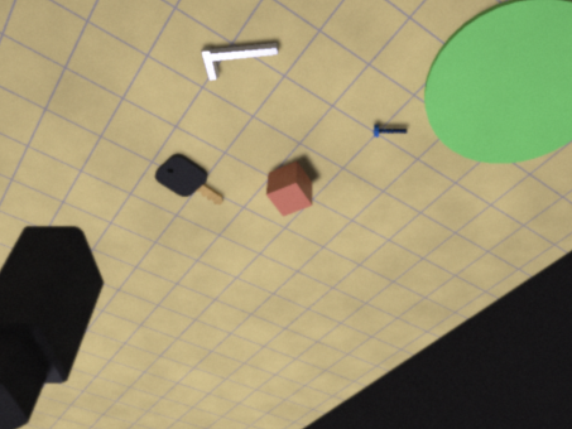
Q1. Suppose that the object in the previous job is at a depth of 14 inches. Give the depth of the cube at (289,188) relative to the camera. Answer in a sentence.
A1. The depth is 13.3 inches.

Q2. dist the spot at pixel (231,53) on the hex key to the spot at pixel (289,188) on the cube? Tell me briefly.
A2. Roughly 3.3 inches.

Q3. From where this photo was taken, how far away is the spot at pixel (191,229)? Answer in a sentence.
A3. The camera is 15.6 inches from the spot at pixel (191,229).

